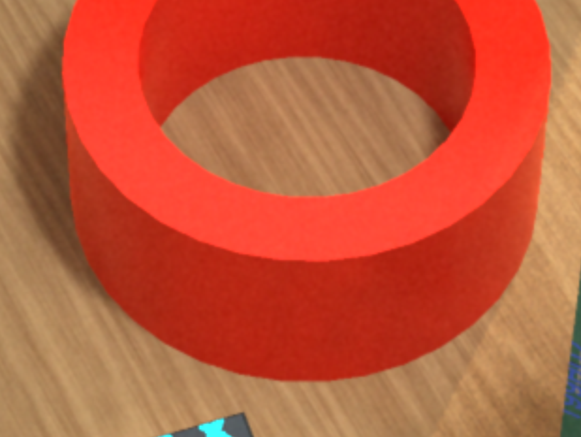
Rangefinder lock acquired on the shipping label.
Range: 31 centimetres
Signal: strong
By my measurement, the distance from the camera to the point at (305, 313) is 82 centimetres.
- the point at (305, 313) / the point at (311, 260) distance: 2 centimetres
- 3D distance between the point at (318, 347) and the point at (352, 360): 1 centimetre
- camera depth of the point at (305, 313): 82 centimetres
